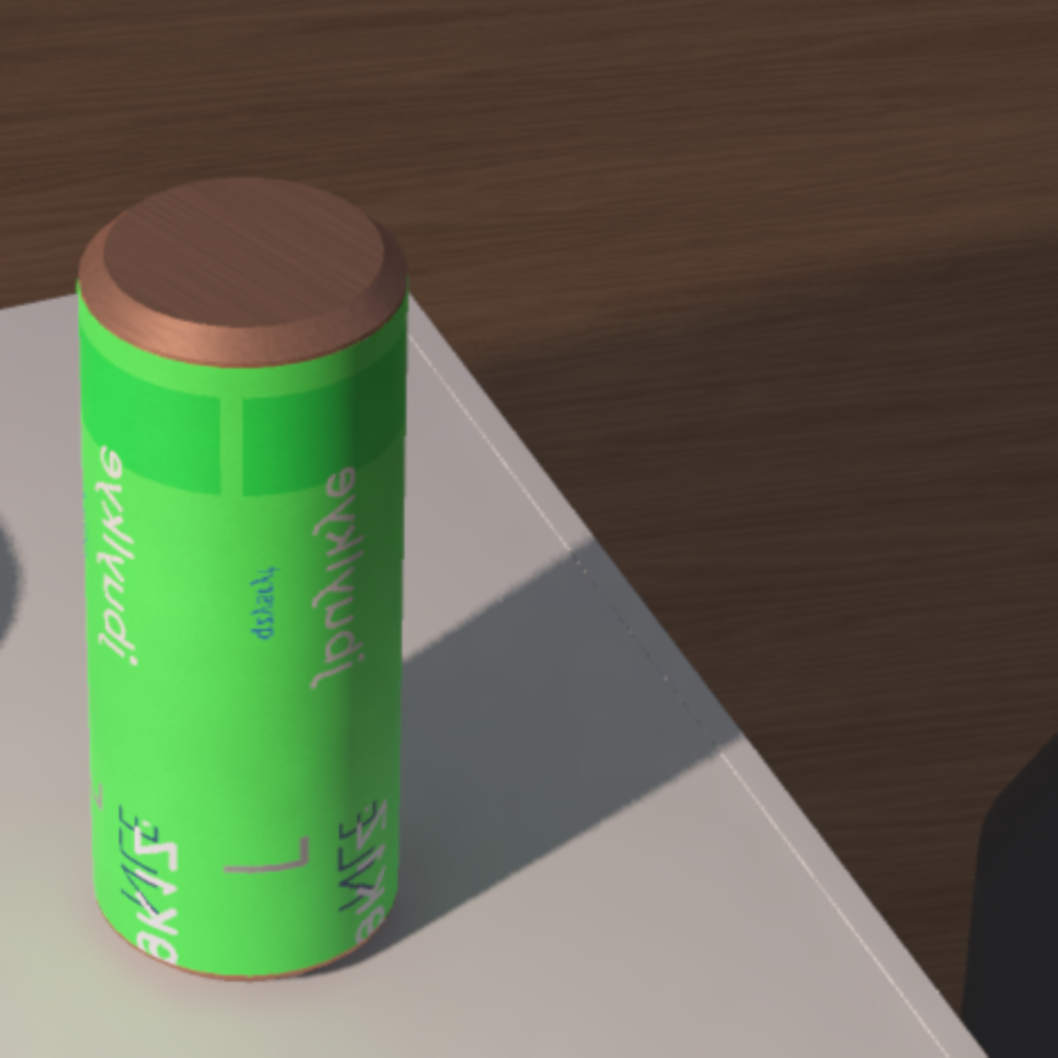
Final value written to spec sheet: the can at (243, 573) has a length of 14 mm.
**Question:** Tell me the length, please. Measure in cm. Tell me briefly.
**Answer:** Roughly 13.9 centimetres. The 14 mm figure must have the wrong number or unit.

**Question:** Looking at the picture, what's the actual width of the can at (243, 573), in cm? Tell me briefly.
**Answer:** About 5.2 centimetres across.

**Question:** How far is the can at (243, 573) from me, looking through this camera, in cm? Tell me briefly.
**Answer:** The depth is 82.7 centimetres.

